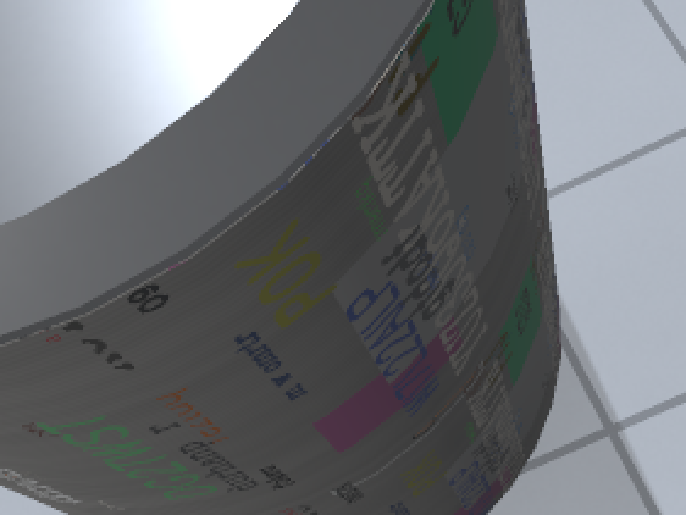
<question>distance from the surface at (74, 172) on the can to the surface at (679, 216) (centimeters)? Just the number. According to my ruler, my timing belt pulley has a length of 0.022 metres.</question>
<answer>12.6</answer>
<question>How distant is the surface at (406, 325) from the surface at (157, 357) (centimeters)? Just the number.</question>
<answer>2.5</answer>
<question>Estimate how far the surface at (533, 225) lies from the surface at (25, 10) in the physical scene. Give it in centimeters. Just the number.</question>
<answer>5.9</answer>
